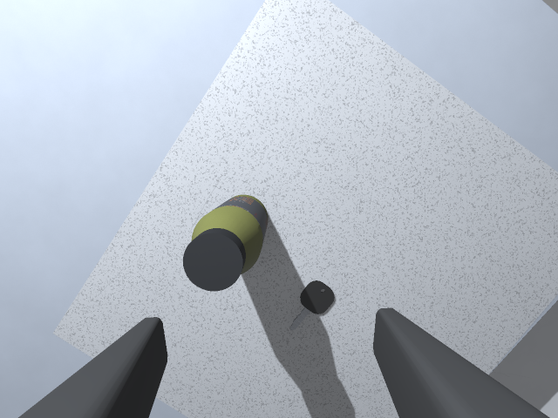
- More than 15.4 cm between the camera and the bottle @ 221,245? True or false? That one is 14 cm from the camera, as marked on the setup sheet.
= False.
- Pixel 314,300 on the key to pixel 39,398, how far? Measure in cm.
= 24.5
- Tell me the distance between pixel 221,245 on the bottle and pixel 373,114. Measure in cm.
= 16.1
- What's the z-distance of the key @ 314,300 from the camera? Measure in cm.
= 25.8
